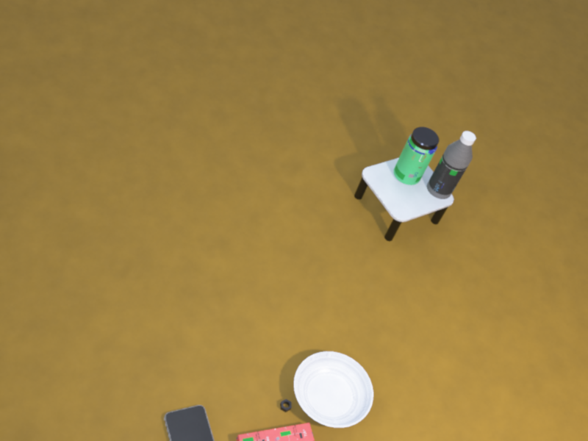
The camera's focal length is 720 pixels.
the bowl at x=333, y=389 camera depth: 1.38 m
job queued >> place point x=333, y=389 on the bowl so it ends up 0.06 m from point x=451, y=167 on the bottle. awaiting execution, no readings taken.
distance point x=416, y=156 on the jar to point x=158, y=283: 0.62 m
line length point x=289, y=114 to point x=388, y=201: 0.4 m
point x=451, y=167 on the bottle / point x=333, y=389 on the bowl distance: 0.55 m
